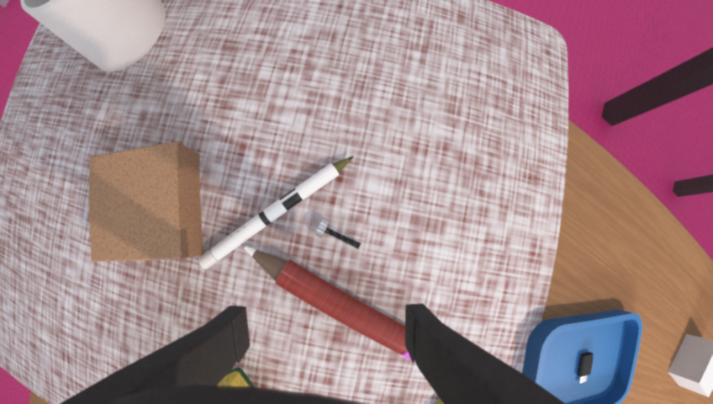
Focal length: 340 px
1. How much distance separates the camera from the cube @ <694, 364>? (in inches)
7.7 inches
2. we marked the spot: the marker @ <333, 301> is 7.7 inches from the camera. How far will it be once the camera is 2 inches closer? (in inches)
5.7 inches
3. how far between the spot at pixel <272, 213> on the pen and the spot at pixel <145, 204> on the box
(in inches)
3.2 inches
